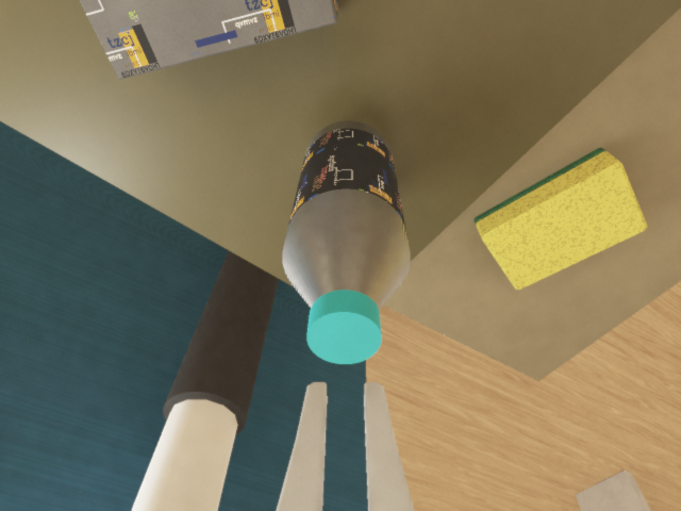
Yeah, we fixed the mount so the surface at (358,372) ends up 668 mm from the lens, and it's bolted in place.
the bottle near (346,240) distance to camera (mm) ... 154
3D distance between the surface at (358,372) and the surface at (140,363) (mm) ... 319
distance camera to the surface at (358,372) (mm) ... 668
